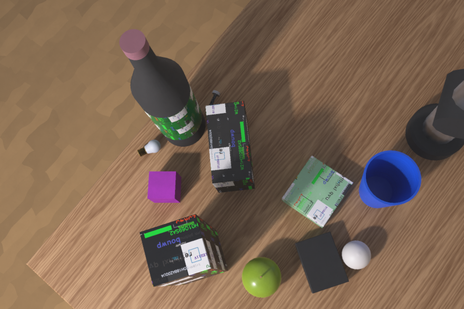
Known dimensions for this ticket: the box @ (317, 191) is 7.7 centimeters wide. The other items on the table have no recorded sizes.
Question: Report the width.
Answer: 7.7 centimeters

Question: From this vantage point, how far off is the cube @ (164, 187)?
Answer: roughly 74.4 centimeters

